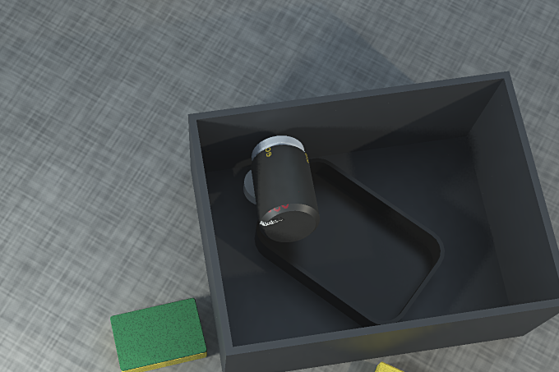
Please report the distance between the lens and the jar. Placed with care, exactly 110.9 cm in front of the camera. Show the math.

Depth = 110.9 cm (as stated)
No estimate is needed, so the answer is 110.9 cm.
